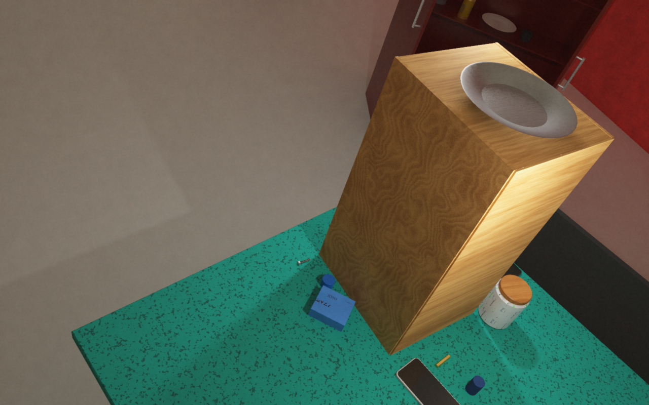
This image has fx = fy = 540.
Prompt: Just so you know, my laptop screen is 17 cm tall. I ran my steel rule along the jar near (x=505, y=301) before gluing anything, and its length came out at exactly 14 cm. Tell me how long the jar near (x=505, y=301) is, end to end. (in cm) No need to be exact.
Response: 14 cm

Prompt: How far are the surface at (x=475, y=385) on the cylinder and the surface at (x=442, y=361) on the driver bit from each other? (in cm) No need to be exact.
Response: 9 cm

